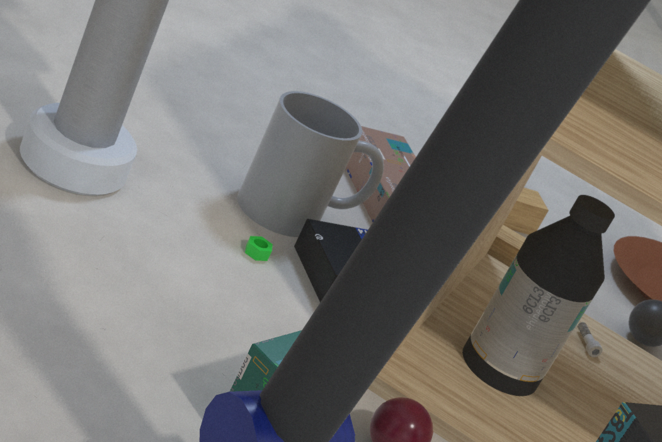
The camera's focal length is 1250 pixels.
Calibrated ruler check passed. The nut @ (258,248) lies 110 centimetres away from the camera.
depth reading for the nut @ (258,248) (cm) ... 110
